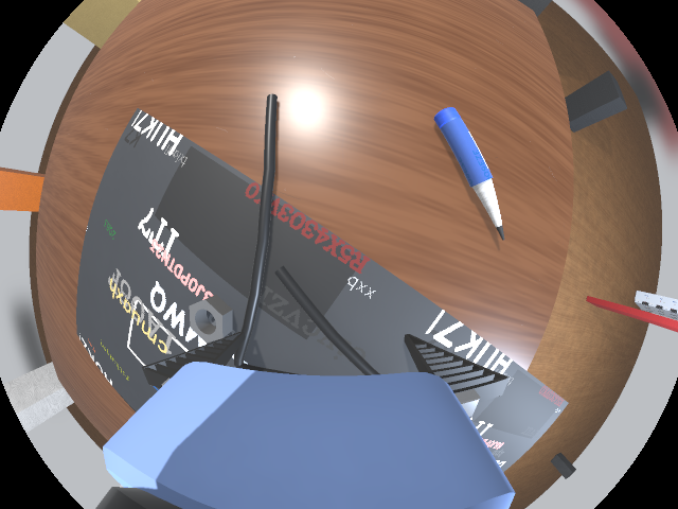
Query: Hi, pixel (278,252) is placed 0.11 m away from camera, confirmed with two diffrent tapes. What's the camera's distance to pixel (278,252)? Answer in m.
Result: 0.11 m
